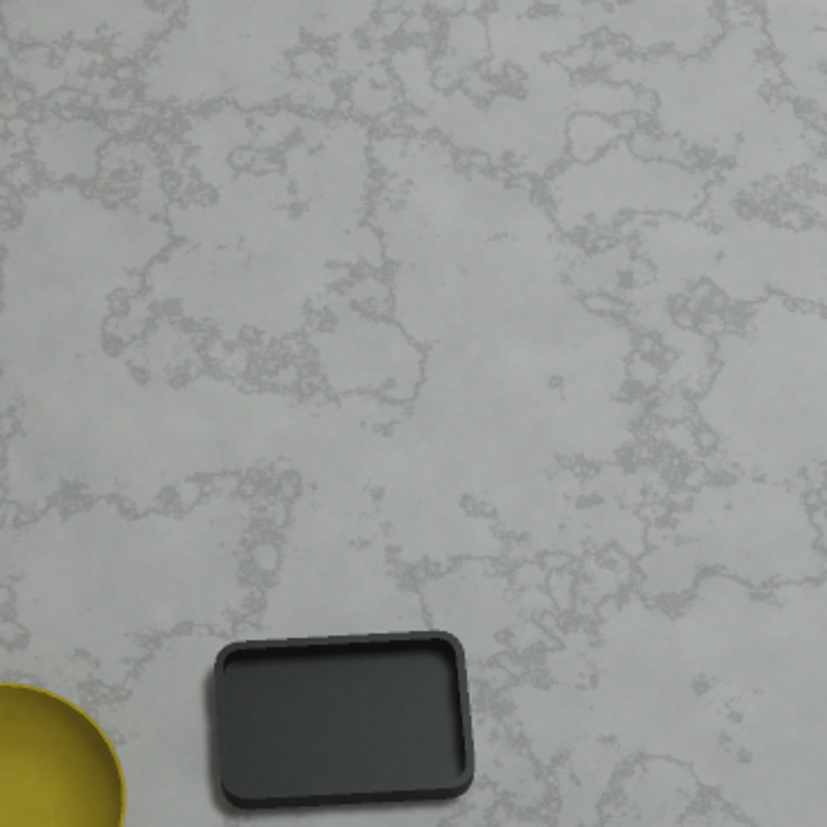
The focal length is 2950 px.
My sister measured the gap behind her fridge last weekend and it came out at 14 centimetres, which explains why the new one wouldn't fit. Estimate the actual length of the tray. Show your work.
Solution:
Distance: about 213.0 cm
Endpoints: (219, 726), (470, 712)
Apparent span = sqrt((470 - 219)^2 + (726 - 712)^2) = 251 px
Physical span = distance * apparent span / focal length = 213.0 * 251 / 2950 = 18.1 cm
